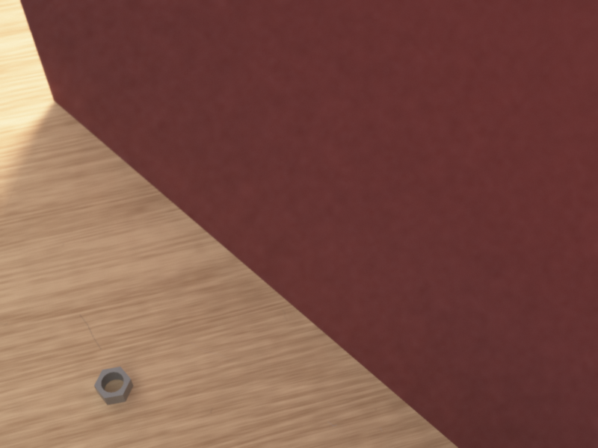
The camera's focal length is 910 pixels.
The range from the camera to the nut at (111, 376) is 11 inches.
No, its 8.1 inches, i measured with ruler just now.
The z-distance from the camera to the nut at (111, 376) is 8.1 inches.
